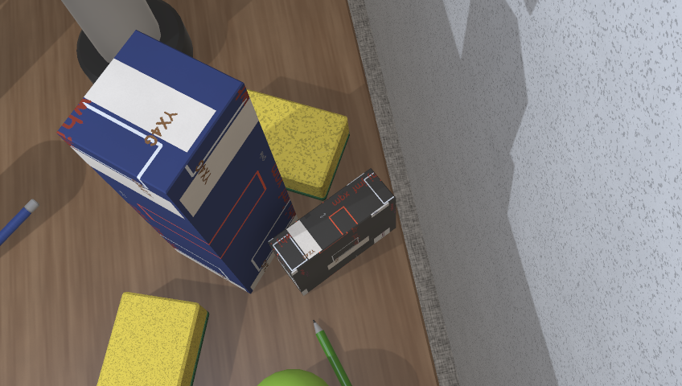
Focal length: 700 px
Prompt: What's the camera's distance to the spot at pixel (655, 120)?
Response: about 31.8 centimeters

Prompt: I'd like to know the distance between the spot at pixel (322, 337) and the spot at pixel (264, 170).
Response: about 14.9 centimeters

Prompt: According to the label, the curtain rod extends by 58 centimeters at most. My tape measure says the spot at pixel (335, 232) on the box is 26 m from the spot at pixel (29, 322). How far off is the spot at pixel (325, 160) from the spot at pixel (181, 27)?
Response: about 18 centimeters

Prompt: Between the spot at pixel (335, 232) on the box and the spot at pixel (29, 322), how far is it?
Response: That 26 m doesn't fit this picture. I'd estimate 26.2 centimeters.

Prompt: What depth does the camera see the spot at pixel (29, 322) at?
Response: about 55.6 centimeters

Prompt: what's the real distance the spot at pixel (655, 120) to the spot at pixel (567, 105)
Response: about 11.2 centimeters

